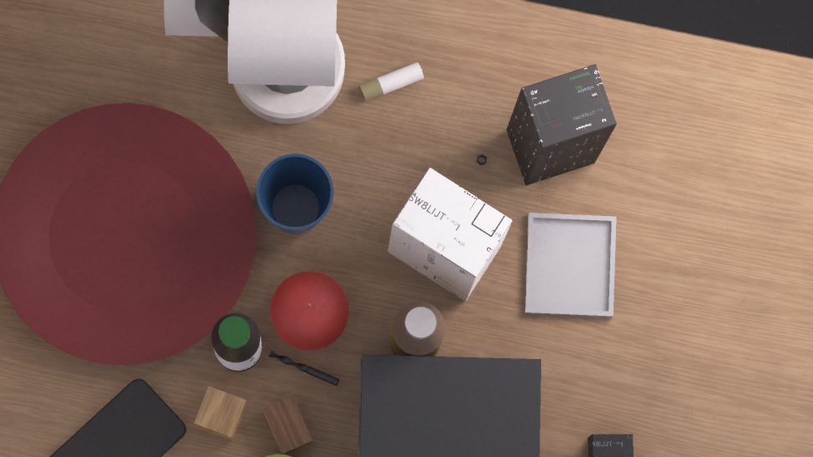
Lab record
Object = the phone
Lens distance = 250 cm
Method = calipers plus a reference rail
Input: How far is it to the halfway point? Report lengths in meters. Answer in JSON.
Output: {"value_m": 1.25}
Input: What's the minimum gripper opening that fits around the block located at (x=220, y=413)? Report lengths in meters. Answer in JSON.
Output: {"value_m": 0.04}
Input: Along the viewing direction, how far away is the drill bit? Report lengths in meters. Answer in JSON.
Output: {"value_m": 2.51}
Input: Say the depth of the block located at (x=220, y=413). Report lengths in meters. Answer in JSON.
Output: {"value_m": 2.47}
